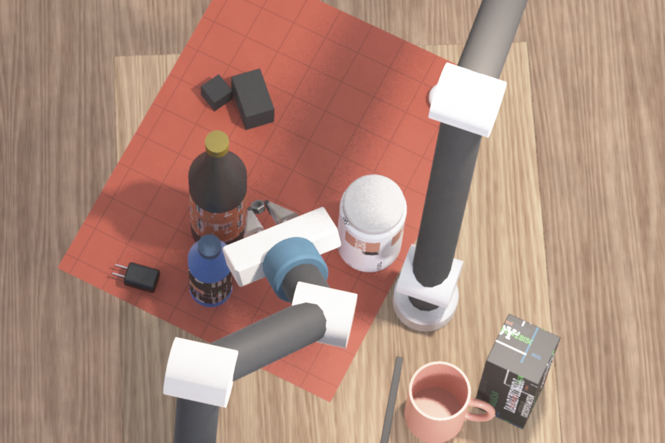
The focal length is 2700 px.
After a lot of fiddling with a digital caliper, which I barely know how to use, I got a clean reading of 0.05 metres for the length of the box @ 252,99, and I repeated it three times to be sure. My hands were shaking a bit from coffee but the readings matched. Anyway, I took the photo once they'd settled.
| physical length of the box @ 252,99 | 0.05 metres |
